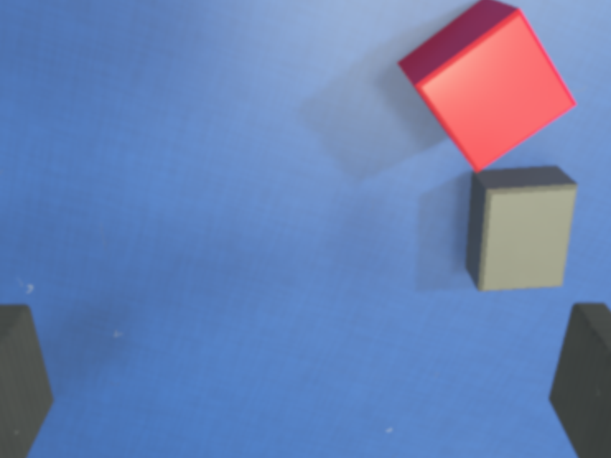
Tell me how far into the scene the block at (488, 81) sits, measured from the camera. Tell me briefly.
Close to 6.3 in.

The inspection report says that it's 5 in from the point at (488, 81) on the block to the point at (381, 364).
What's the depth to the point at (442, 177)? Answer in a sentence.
That's 8.2 in.

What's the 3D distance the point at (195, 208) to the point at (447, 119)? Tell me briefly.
Straight line: 3.6 in.

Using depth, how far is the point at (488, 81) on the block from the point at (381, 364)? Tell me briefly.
According to the information above, 5 in.

